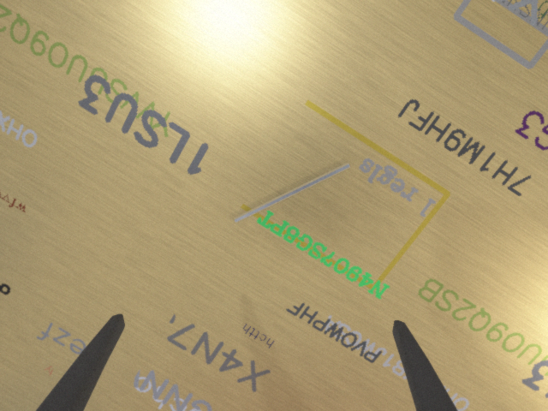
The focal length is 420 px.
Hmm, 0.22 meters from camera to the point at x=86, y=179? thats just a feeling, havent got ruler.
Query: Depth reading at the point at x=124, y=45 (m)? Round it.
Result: 0.24
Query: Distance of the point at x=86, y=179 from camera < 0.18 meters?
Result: no
